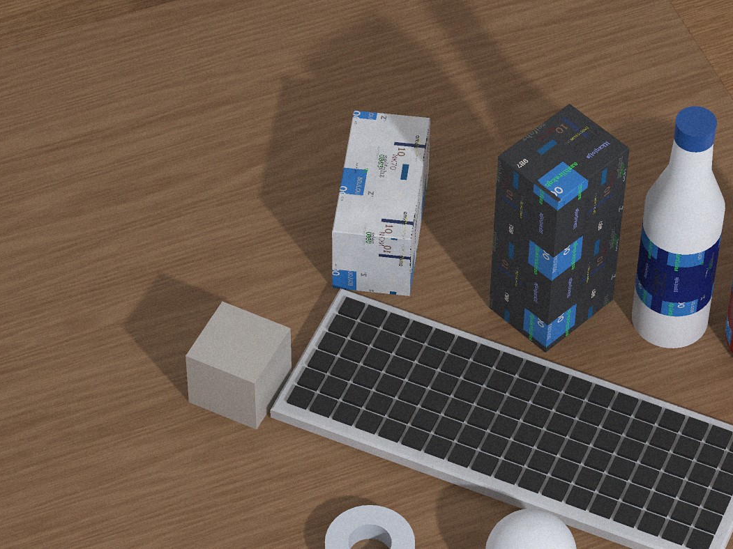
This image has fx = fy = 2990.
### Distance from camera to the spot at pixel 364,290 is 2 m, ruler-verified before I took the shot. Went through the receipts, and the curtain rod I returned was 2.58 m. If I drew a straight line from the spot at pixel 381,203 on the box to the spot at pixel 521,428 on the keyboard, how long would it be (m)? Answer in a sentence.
As the crow flies, the spot at pixel 381,203 on the box to the spot at pixel 521,428 on the keyboard is 0.18 m.

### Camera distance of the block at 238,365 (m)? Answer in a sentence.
The z-distance from the camera to the block at 238,365 is 1.9 m.

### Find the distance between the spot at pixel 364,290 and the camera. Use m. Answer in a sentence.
The distance from the camera to the spot at pixel 364,290 is 2 m.

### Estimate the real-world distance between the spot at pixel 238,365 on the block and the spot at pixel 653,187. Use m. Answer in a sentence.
The distance from the spot at pixel 238,365 on the block to the spot at pixel 653,187 is 0.29 m.

